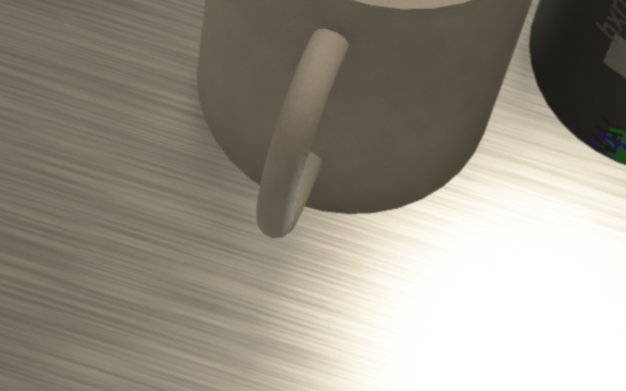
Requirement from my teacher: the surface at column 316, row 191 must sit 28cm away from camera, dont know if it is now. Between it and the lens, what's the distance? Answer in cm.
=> 62.8cm
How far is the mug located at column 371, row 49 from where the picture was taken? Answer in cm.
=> 55.8cm
